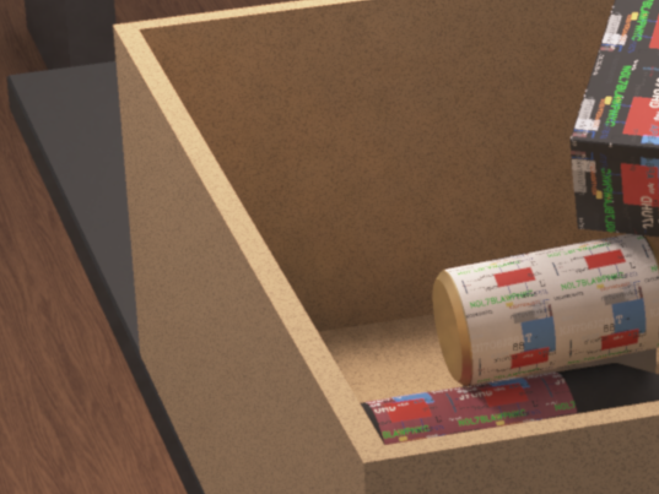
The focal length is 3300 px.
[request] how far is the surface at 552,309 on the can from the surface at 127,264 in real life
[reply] 0.47 metres
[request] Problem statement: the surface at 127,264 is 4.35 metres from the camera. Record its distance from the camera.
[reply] 4.35 metres
